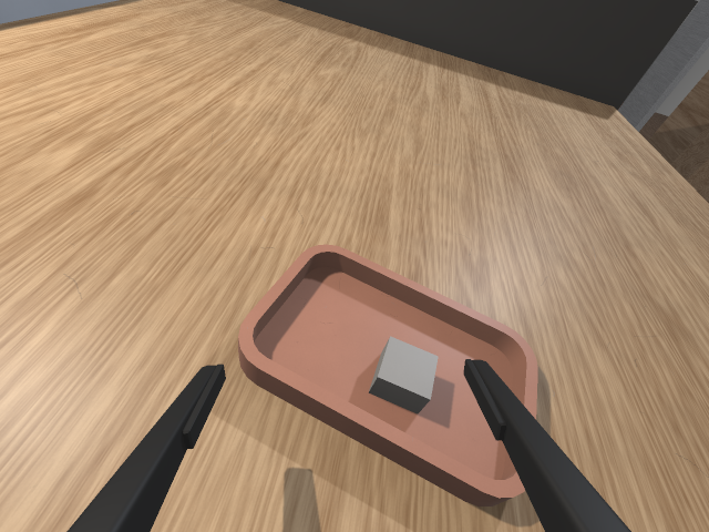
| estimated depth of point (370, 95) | 49 cm. |
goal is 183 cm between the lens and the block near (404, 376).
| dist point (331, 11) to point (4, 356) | 84 cm. |
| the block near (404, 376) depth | 18 cm. |
